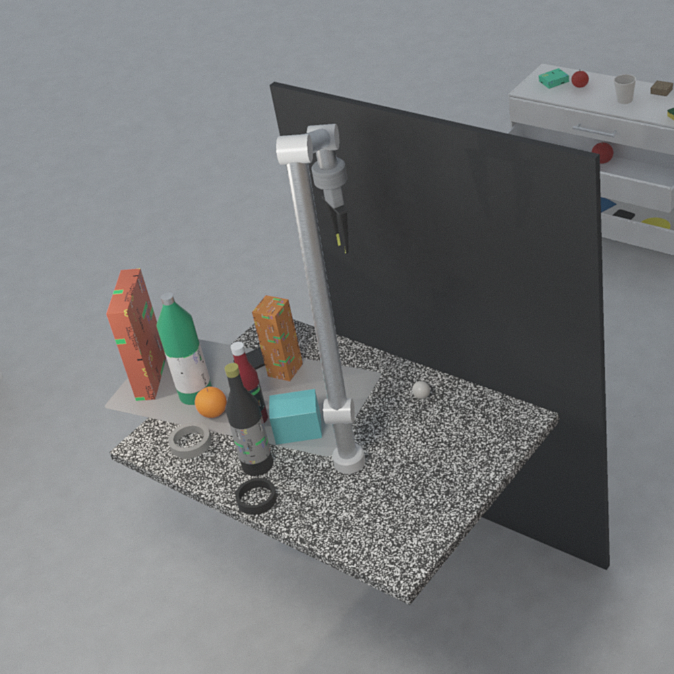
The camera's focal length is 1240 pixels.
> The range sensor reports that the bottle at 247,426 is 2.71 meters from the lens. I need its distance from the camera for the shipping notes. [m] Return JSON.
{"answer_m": 2.71}
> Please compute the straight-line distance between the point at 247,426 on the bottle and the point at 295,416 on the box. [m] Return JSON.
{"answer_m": 0.15}
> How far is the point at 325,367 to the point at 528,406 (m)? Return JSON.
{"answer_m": 0.53}
